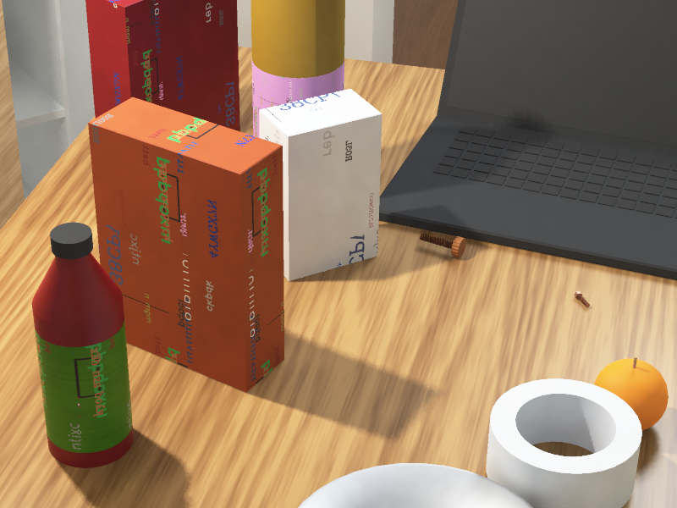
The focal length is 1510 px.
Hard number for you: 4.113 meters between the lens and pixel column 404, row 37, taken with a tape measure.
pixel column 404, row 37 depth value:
4.113 meters
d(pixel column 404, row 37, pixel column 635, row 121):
2.194 meters
